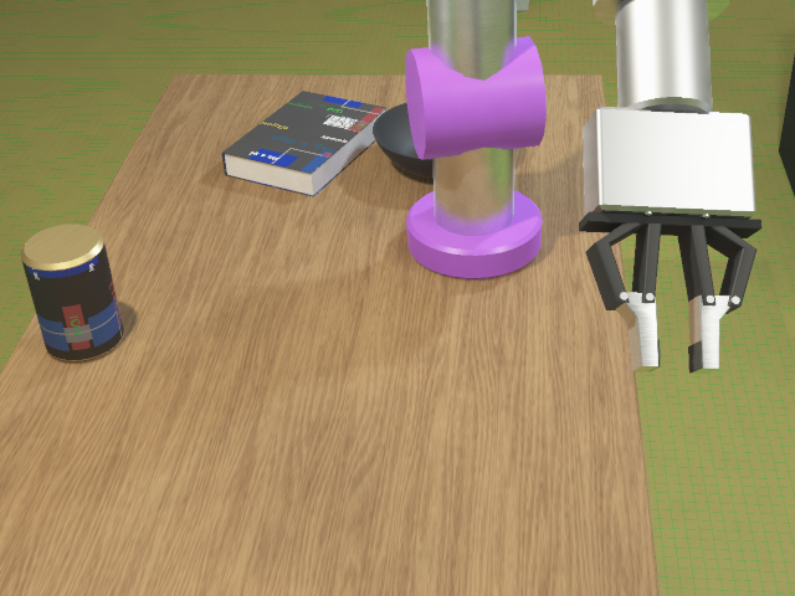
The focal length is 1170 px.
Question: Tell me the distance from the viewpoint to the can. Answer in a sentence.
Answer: Along the camera's viewing axis, the can is 1.044m out.

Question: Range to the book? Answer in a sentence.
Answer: Measured from the camera, the book is 1.362m away.

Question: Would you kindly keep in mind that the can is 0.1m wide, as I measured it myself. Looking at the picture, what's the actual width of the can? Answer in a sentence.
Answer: The width across the can works out to 0.1m.

